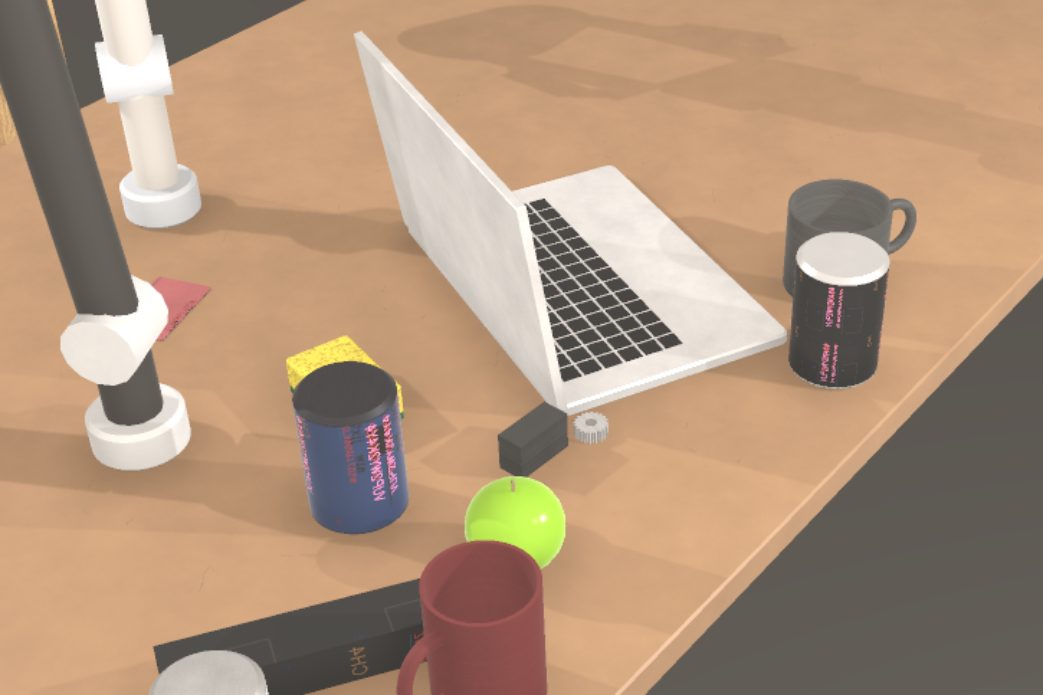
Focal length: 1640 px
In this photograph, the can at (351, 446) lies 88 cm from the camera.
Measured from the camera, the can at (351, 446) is 88 cm away.
